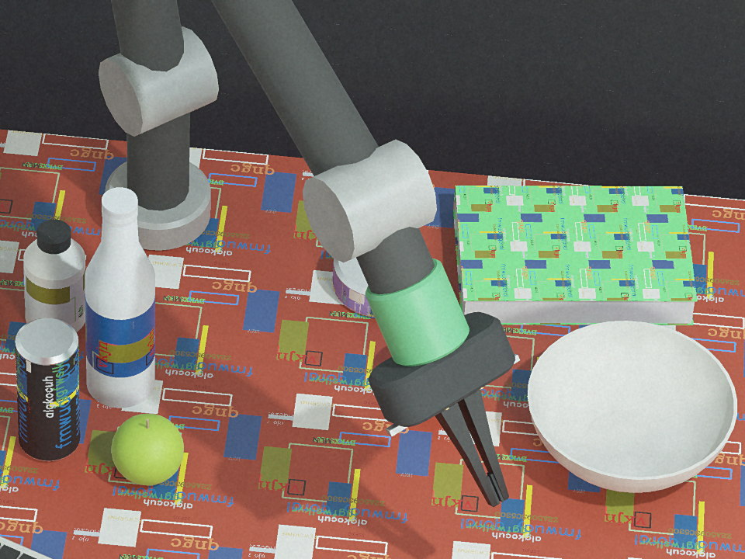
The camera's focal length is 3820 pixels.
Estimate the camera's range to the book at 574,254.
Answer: approximately 3.47m
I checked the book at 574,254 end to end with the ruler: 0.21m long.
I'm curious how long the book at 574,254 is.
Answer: 0.21m
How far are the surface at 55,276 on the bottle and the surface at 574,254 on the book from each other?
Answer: approximately 0.47m
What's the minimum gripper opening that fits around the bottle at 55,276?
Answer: approximately 0.05m
